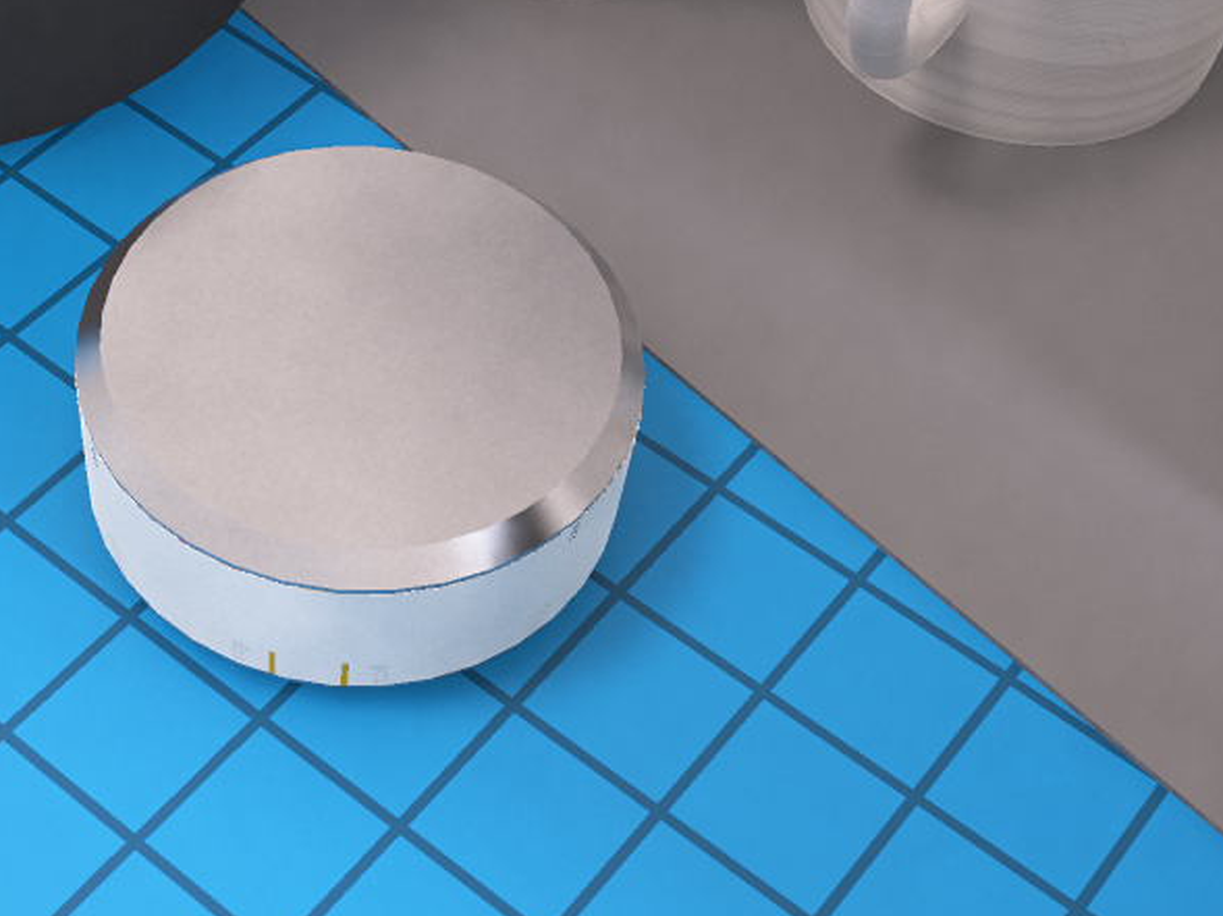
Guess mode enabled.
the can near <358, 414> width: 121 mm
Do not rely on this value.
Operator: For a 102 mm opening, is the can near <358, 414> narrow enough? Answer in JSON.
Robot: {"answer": true}
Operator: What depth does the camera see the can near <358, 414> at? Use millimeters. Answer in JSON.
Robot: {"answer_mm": 288}
